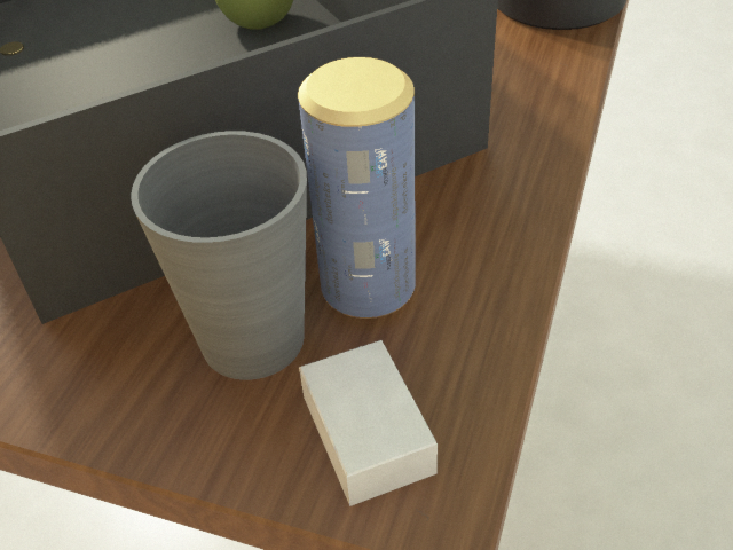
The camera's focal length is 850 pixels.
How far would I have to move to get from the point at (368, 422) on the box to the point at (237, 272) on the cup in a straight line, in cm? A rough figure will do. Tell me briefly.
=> Just about 9 cm.
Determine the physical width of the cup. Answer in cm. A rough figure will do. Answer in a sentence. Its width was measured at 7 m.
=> I think there's been a mix-up: it looks like 7 cm, not 7 m.
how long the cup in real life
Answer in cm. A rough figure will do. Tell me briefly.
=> Roughly 12 cm.
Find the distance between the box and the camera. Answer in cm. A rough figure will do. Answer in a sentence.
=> It's 38 cm away.
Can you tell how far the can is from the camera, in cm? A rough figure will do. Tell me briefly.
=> Roughly 39 cm from the viewpoint.
